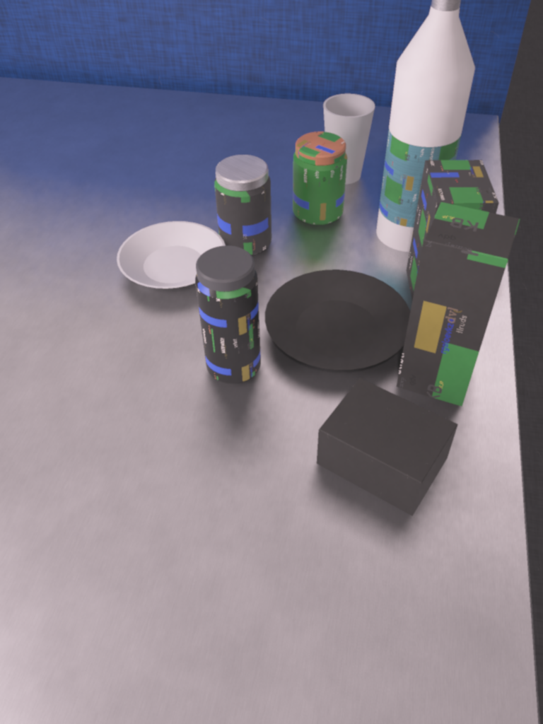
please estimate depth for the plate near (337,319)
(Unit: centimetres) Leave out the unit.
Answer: 79
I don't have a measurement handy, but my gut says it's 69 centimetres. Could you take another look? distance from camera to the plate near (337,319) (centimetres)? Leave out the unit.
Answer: 79
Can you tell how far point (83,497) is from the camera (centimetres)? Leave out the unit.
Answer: 63
